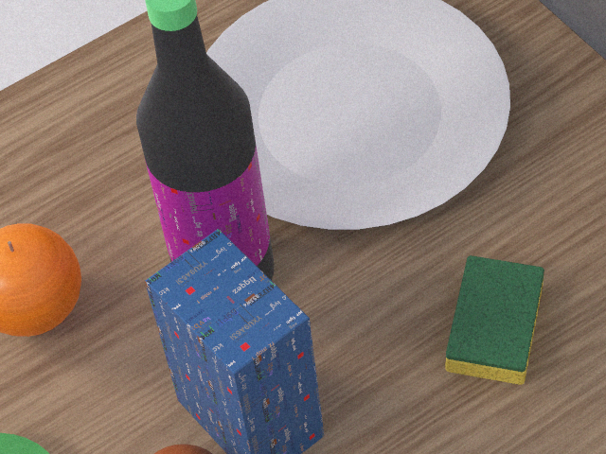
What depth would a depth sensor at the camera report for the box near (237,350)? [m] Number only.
0.971
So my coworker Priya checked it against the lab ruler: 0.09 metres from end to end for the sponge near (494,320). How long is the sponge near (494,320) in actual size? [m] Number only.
0.09
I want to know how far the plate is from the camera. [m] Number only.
1.279
